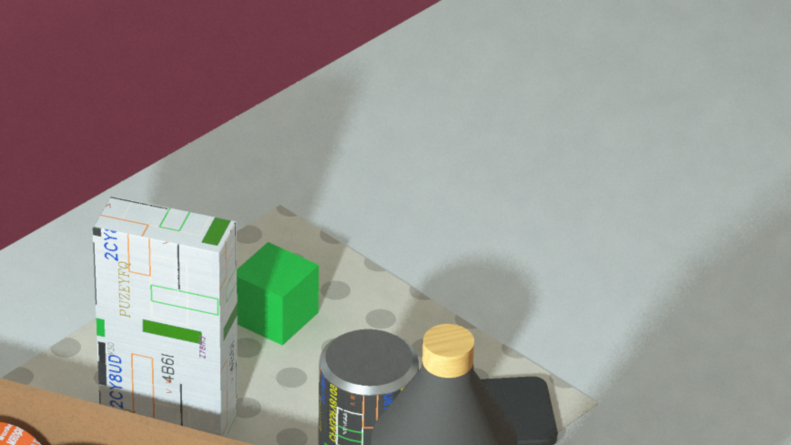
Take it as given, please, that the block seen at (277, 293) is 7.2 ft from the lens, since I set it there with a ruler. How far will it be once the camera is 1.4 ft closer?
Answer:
It works out to 5.8 ft.
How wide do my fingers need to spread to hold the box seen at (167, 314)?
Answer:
The width of the box seen at (167, 314) is 0.3 ft.
